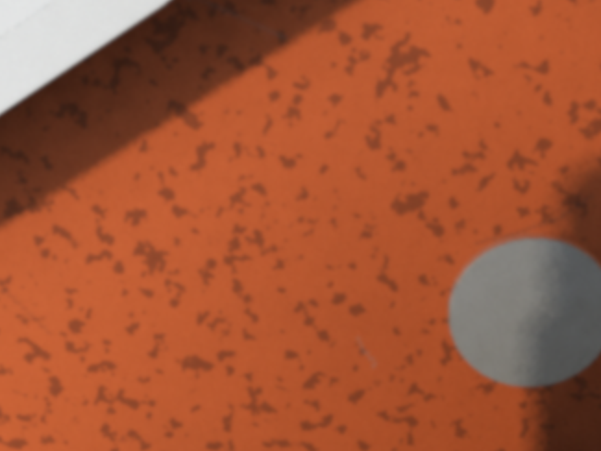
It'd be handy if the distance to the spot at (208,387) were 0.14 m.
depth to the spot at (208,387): 0.15 m
